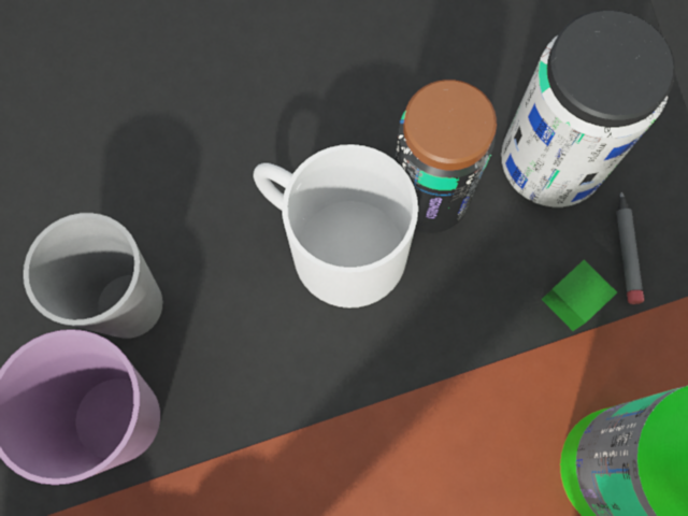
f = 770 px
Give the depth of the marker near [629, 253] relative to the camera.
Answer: Approximately 58.4cm
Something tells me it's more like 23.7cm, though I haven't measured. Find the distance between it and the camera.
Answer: Approximately 58.4cm
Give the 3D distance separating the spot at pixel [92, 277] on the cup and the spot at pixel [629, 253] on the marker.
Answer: Approximately 40.3cm
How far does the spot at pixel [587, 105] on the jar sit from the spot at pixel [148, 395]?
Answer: Approximately 33.6cm
